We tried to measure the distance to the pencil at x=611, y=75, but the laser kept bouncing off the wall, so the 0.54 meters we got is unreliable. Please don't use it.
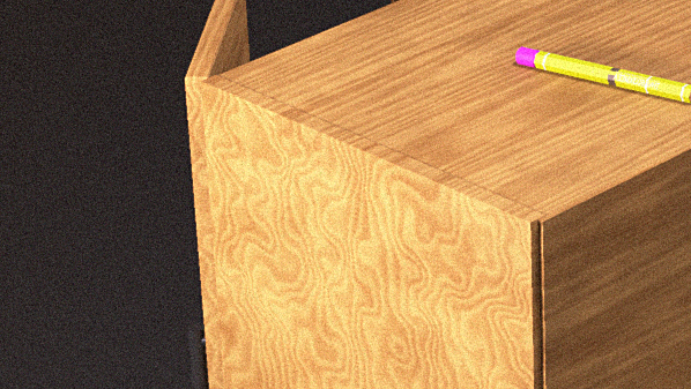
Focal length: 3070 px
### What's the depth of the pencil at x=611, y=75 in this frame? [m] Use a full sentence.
In camera coordinates, the pencil at x=611, y=75 has a depth of 1.8 meters.

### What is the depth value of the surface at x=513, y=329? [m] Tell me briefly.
The depth at the surface at x=513, y=329 is 1.69 meters.

